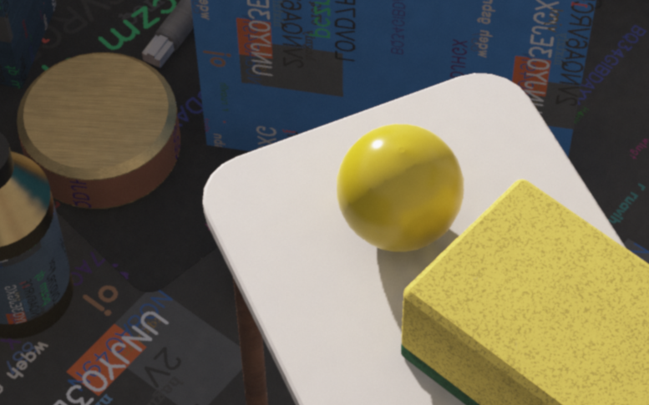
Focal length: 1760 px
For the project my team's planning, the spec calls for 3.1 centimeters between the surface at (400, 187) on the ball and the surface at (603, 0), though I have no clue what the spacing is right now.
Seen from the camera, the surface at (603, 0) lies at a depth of 101.7 centimeters.
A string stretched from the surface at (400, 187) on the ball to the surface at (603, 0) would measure 48.4 centimeters.
